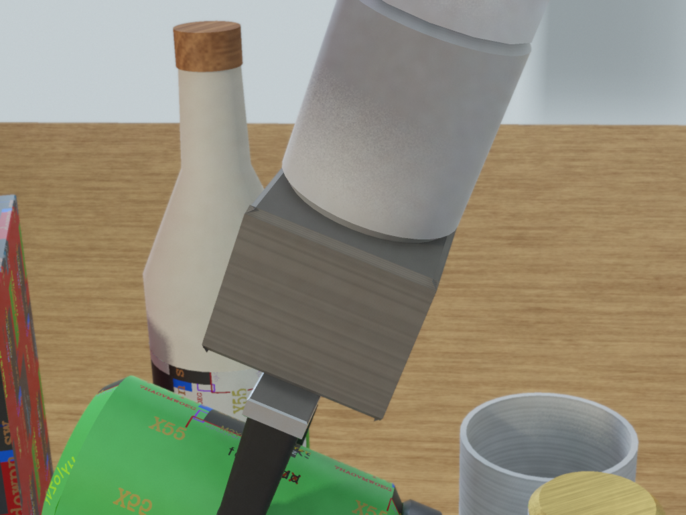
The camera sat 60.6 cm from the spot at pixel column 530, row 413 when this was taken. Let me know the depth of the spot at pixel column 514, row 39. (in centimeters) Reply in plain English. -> The camera is 29.3 cm from the spot at pixel column 514, row 39.
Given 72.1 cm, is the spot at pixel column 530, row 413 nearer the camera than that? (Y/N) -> Y.
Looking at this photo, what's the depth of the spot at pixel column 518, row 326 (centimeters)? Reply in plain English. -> 305.9 cm from the camera.
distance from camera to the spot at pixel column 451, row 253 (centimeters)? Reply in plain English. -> Depth: 356.3 cm.
